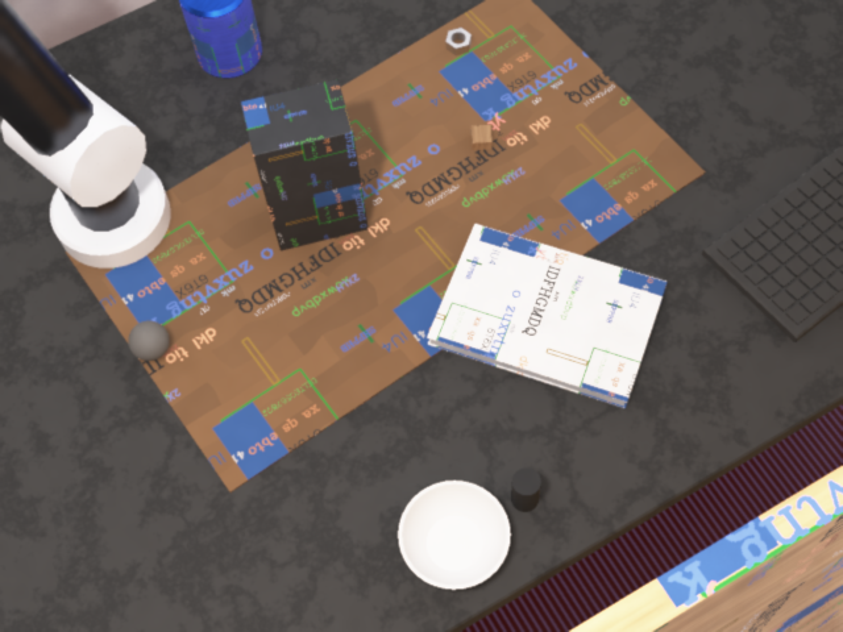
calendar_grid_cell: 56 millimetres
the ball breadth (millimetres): 39
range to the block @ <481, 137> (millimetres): 1334
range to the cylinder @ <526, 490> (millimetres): 1120
